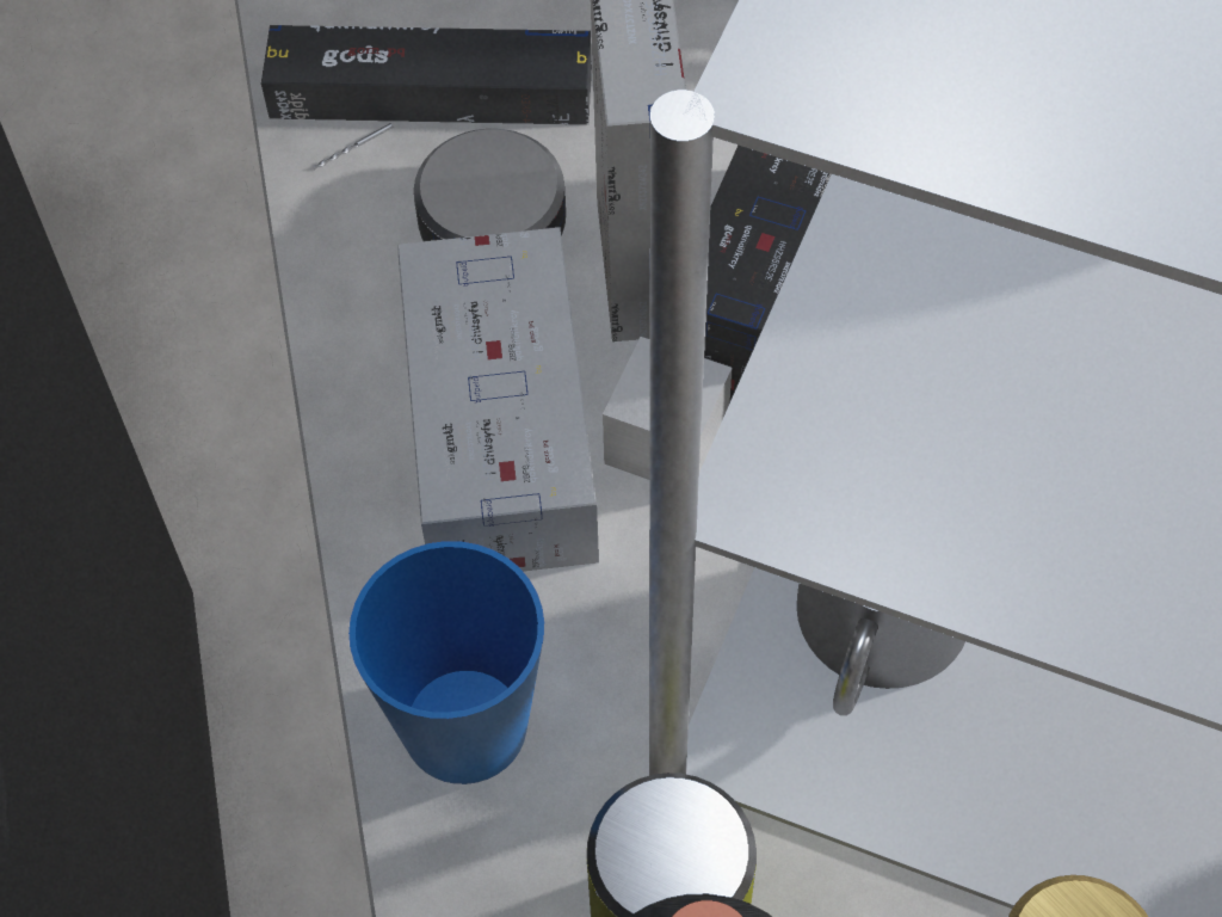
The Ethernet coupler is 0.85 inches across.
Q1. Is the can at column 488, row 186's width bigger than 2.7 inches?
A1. yep

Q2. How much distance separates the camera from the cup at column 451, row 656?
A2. about 42.5 inches

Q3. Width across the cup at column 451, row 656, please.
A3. about 3.4 inches

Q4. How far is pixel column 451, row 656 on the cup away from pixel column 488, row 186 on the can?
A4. about 11.1 inches

